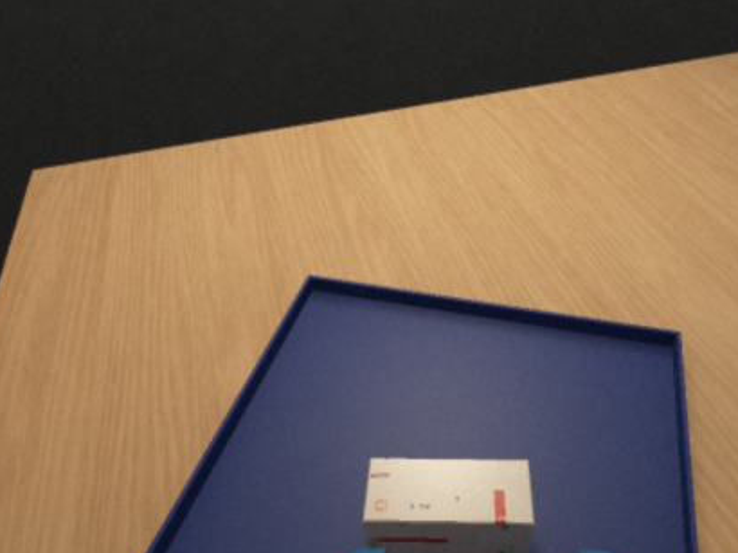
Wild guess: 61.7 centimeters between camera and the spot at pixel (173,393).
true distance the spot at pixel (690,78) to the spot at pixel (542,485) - 57 centimeters
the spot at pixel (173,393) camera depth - 39.9 centimeters
